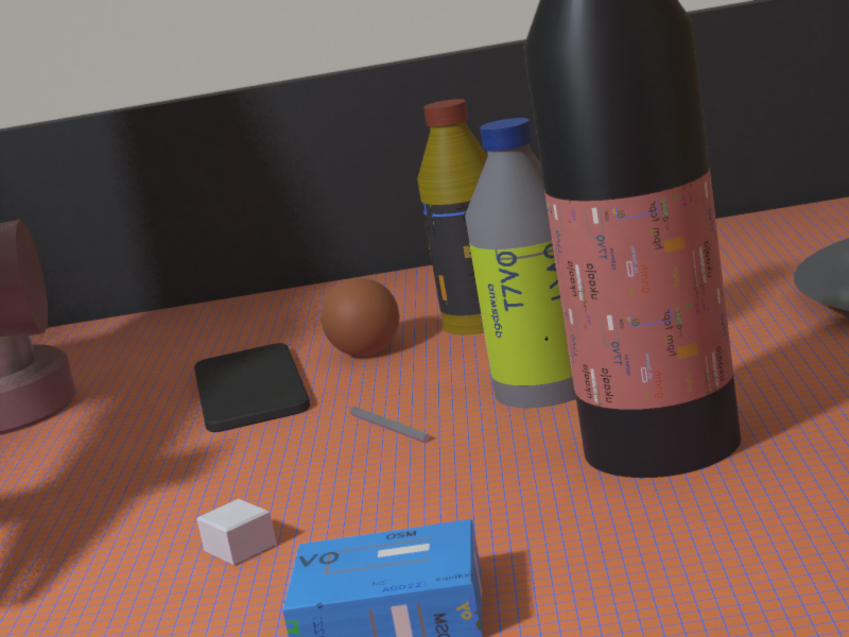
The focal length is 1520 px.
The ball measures 0.055 m across.
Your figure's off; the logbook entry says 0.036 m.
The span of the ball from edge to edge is 0.036 m.
